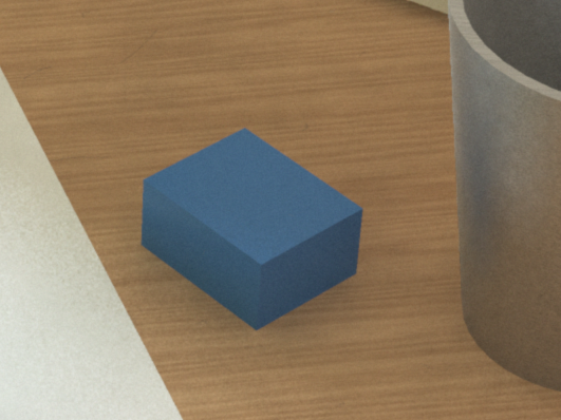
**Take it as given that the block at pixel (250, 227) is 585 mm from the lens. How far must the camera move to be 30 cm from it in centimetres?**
28.5 cm

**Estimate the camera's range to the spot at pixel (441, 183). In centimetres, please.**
approx. 63.4 cm

